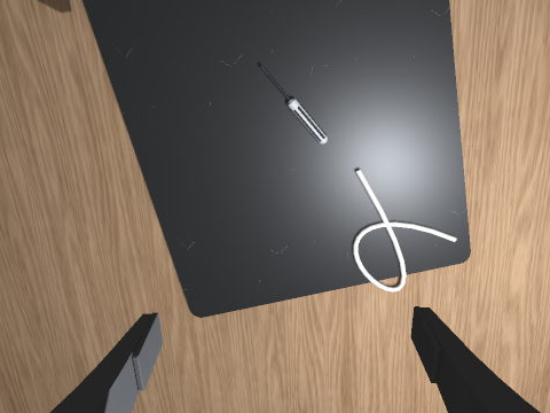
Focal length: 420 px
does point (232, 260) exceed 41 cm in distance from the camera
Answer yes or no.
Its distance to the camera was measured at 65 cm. Yes
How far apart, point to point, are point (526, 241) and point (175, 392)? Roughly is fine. 63 cm
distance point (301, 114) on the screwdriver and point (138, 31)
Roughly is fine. 24 cm
